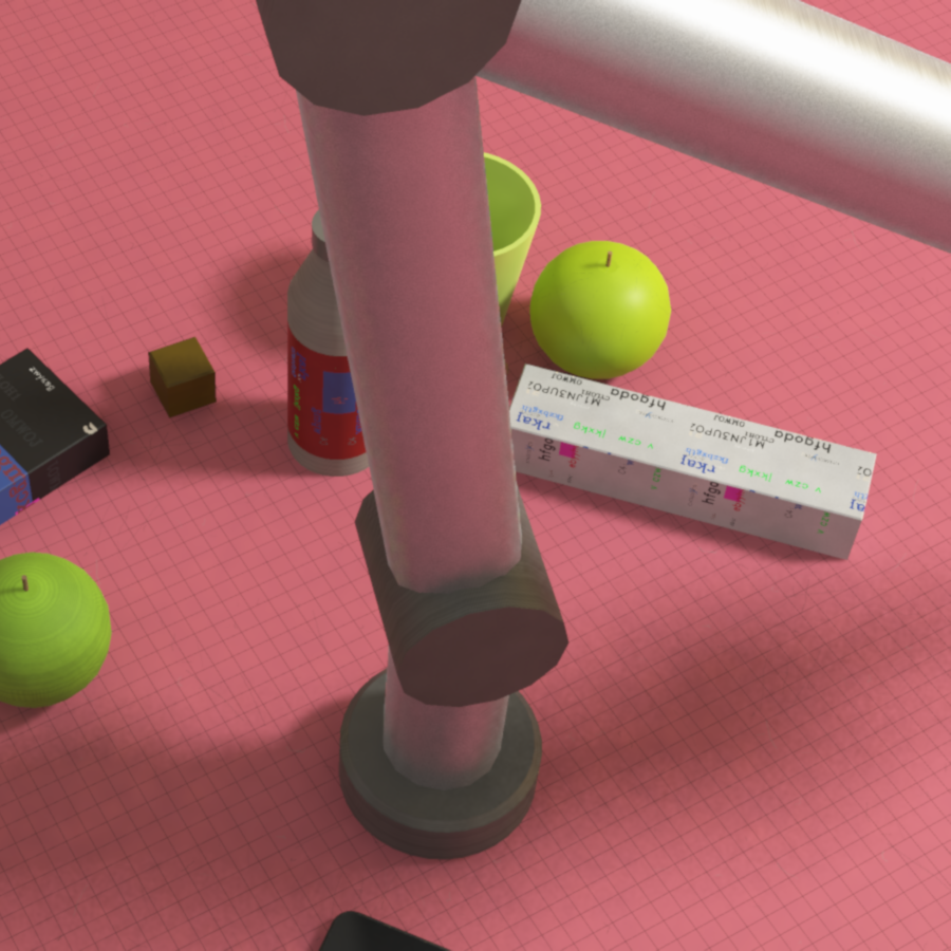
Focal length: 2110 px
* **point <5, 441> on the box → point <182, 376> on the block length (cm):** 10.2
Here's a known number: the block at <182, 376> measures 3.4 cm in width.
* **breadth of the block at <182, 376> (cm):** 3.4
